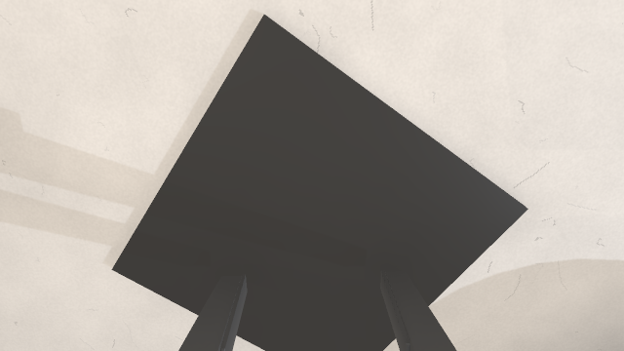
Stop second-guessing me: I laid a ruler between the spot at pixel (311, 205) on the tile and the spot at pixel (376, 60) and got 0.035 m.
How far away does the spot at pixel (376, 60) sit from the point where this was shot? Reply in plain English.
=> Along the camera's viewing axis, the spot at pixel (376, 60) is 0.077 m out.
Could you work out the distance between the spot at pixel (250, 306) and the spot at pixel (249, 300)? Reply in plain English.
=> The distance from the spot at pixel (250, 306) to the spot at pixel (249, 300) is 0.002 m.
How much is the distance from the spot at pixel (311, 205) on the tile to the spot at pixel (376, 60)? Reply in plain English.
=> A string stretched from the spot at pixel (311, 205) on the tile to the spot at pixel (376, 60) would measure 0.035 m.
